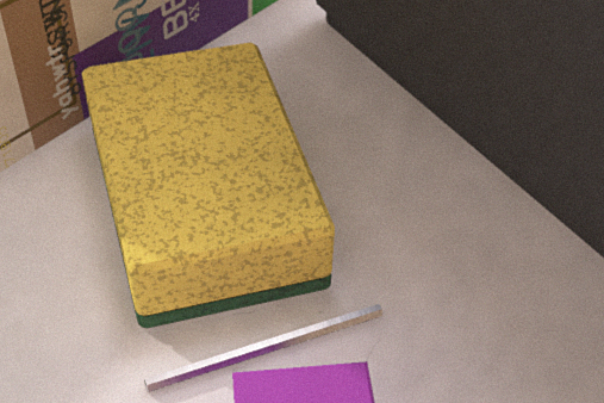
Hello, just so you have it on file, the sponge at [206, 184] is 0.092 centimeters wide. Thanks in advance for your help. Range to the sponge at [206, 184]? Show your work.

0.092 centimeters can't be right, so I'll go by the picture.
True size ≈ 6.6 cm
Opposite edges: (109, 200), (304, 156)
Size in the image = √((304 − 109)² + (200 − 156)²) = 200 px
Focal length ≈ 970 px
Depth = focal length × true size ÷ size in the image = 970 × 6.6 ÷ 200 = 32.0 cm
